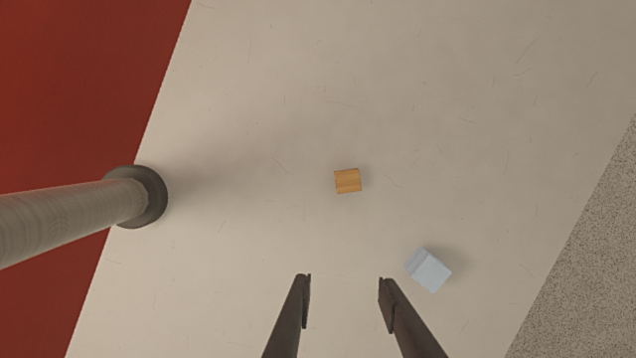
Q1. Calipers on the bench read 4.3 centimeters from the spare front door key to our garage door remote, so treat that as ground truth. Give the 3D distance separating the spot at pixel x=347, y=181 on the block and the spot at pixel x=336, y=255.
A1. Roughly 11.3 centimeters

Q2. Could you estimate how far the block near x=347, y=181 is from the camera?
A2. Roughly 37.6 centimeters

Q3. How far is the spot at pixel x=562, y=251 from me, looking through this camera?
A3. Roughly 104.6 centimeters

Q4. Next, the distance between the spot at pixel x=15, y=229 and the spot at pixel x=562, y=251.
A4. Roughly 144 centimeters

